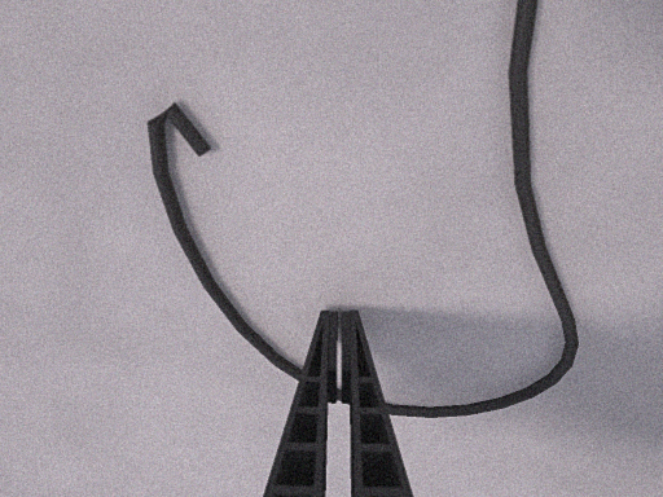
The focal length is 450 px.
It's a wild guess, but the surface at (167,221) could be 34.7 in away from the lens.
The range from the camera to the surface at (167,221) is 4.7 in.
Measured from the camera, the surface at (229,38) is 3.7 in away.
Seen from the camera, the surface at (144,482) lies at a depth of 7.9 in.
